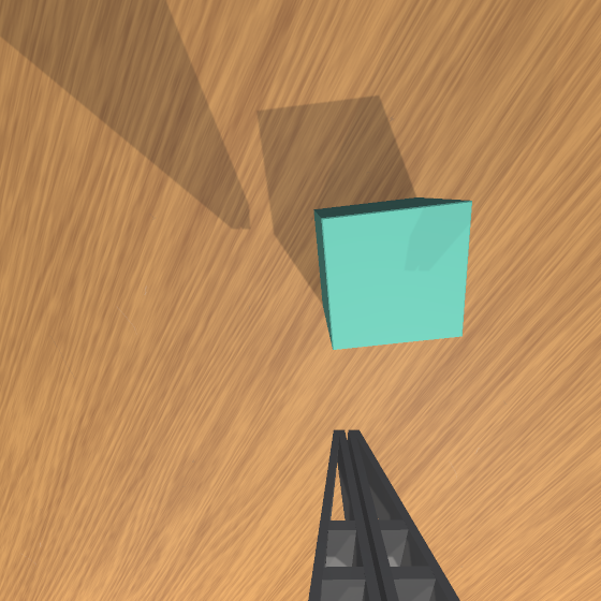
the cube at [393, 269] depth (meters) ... 0.093
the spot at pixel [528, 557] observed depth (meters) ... 0.205
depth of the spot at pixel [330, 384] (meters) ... 0.157
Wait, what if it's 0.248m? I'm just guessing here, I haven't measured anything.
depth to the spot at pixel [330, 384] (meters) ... 0.157
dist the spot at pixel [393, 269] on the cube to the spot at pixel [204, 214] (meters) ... 0.081
